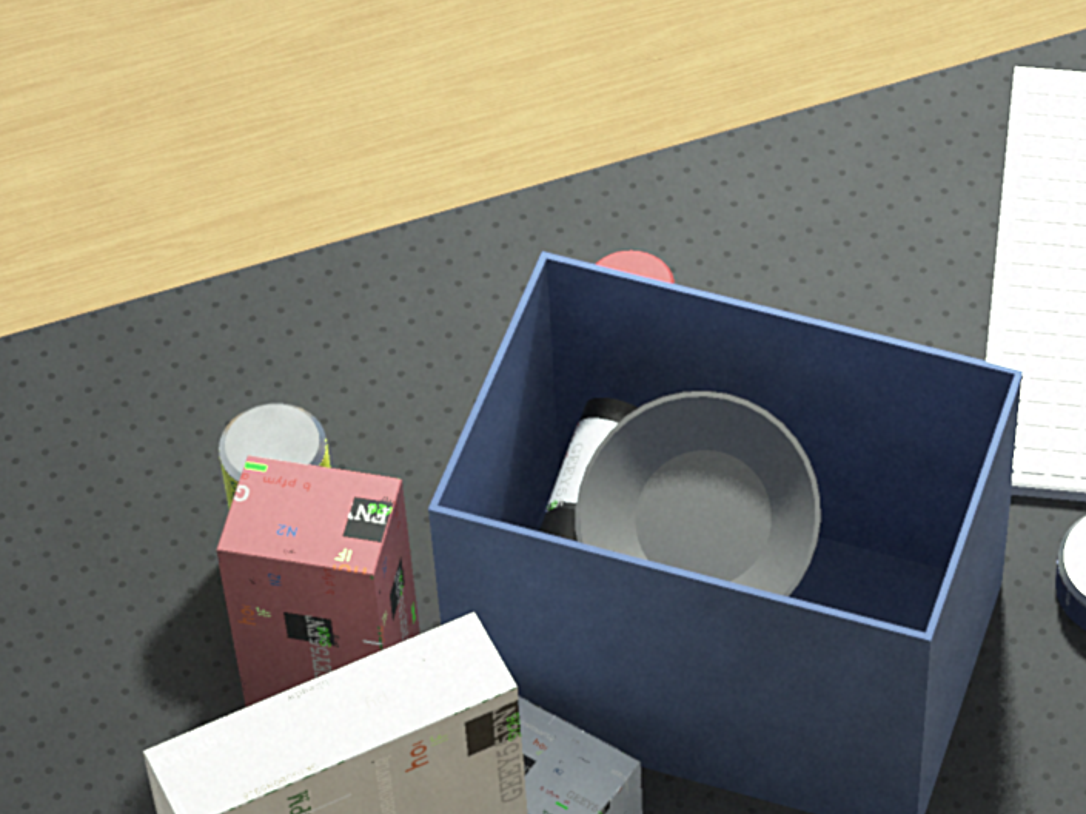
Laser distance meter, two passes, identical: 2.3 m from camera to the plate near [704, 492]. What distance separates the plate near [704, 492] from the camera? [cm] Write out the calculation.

Depth = 230.0 cm (given)
So the depth is 230.0 cm.
